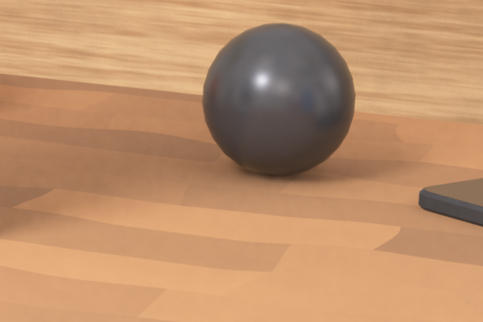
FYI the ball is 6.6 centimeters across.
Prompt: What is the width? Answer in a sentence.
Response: The true width of the ball is 6.6 centimeters.

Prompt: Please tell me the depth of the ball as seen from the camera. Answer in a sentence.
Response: In camera coordinates, the ball has a depth of 105.2 centimeters.

